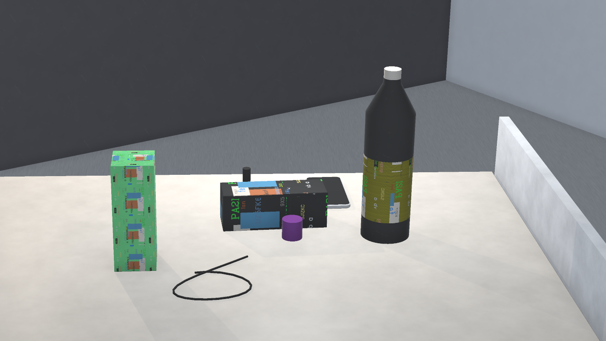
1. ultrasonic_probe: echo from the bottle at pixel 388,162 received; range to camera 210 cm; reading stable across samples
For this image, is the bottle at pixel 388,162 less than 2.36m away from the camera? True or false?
true
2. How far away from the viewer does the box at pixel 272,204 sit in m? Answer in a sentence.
The box at pixel 272,204 is at a depth of 2.19m.
